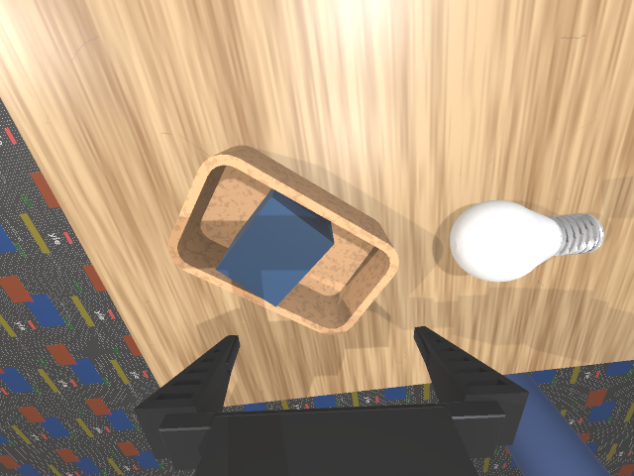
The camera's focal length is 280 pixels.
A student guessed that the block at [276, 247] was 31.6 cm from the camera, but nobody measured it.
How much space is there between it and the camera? about 15.4 cm
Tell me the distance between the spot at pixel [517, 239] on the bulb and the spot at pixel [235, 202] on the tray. about 17.1 cm
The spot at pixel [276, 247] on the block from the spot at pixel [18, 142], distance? about 120.9 cm
